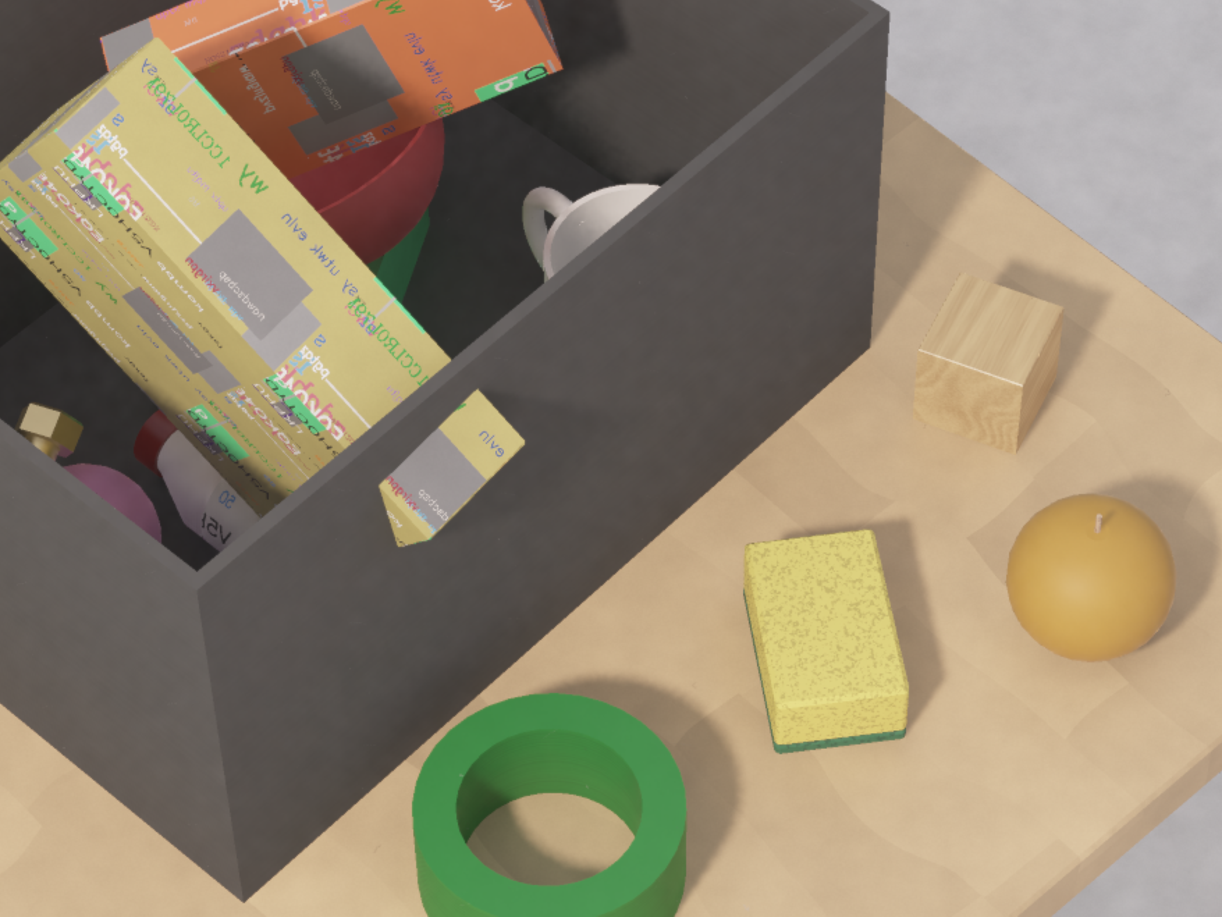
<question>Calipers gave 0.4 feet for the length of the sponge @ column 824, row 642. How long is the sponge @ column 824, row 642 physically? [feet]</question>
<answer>The stated value is 0.4 feet.</answer>
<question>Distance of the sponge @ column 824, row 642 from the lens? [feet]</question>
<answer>7.6 feet.</answer>
